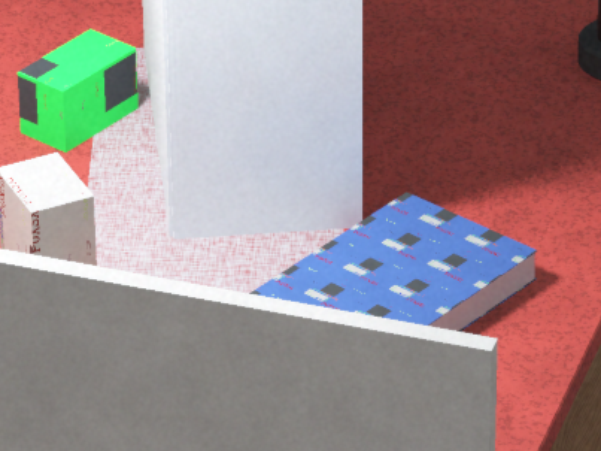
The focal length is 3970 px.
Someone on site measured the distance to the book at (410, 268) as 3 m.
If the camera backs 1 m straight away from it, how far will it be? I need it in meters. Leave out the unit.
4
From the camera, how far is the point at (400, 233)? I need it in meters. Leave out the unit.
3.04
